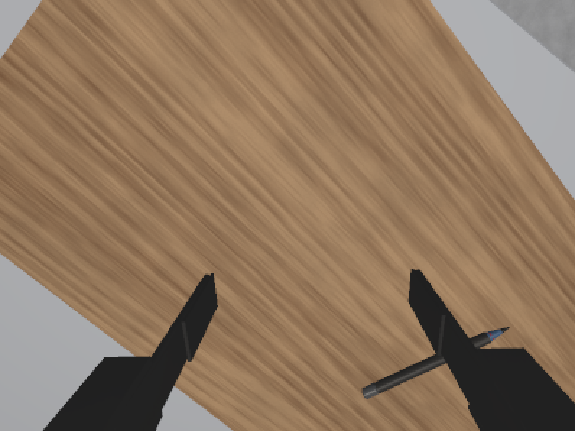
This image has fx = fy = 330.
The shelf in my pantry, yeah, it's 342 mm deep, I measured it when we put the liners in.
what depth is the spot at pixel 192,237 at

Roughly 230 mm.

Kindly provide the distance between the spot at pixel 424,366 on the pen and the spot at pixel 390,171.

147 mm or so.

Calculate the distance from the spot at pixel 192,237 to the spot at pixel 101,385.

145 mm or so.

